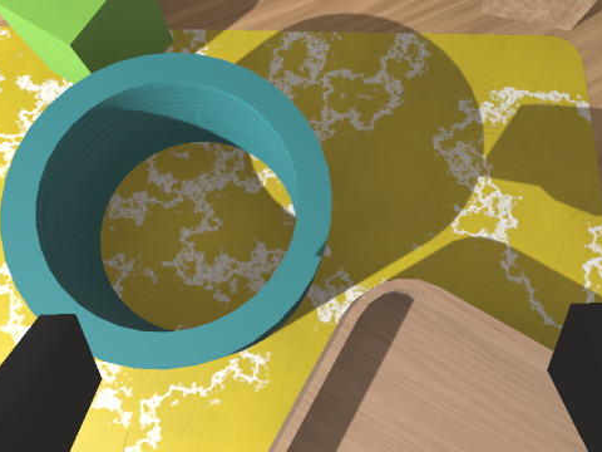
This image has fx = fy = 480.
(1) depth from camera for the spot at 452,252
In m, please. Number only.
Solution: 0.189
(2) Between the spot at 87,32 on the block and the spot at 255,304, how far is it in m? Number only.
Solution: 0.105
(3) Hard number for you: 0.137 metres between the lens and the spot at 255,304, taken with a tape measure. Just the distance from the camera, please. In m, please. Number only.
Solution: 0.137
